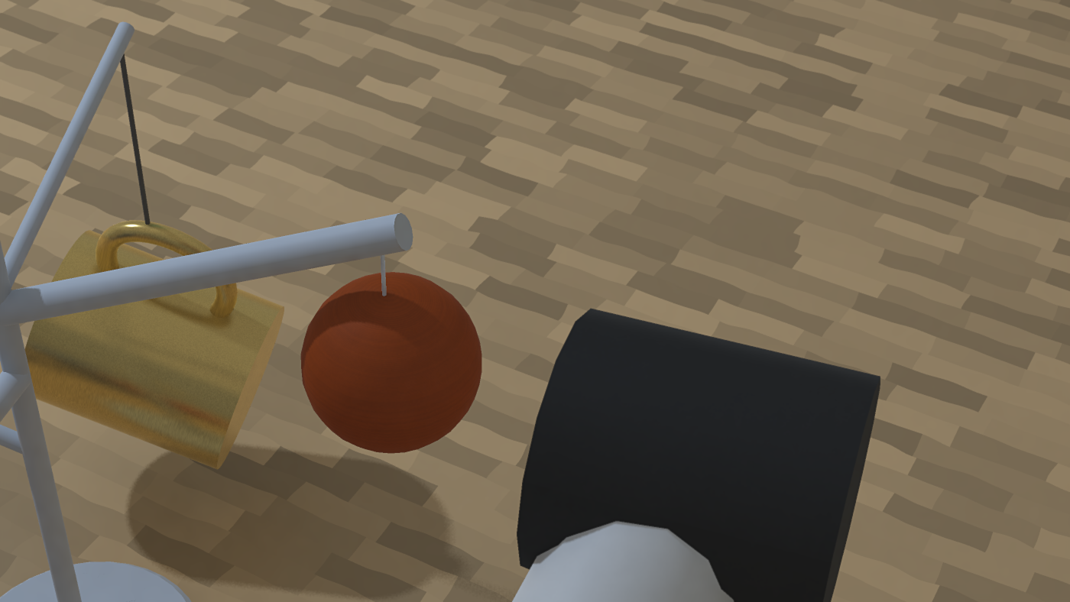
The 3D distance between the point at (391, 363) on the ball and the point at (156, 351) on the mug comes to 0.24 m.
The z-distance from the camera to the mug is 0.82 m.
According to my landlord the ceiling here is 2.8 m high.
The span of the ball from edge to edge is 0.06 m.
